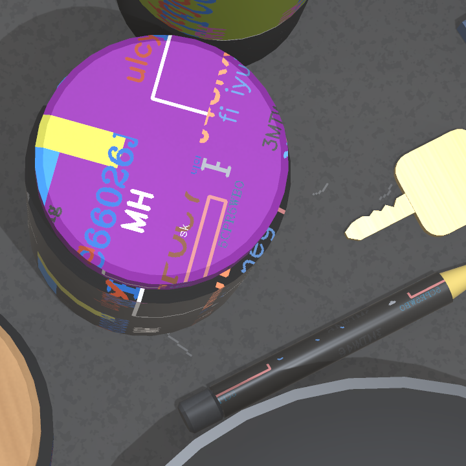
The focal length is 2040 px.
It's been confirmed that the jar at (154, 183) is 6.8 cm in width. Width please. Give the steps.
Physical size = 6.8 cm, as given
So the width is 6.8 cm.
